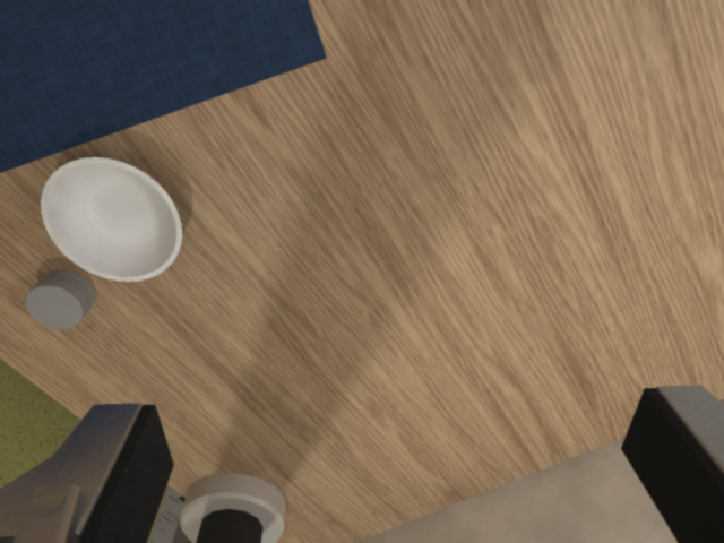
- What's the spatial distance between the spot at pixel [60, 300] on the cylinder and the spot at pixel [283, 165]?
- The distance is about 163 millimeters.
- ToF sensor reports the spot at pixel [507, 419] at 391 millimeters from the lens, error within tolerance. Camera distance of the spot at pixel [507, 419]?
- Based on your figure, 391 millimeters.
